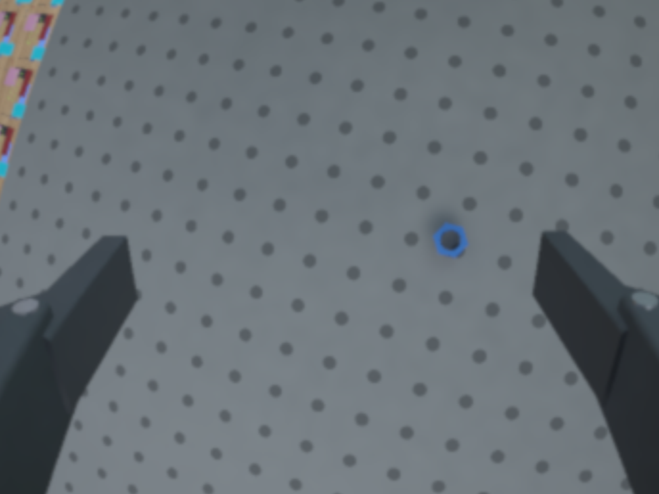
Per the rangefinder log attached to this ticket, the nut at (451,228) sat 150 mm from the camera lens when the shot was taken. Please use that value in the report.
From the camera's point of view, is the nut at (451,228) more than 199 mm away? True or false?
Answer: false
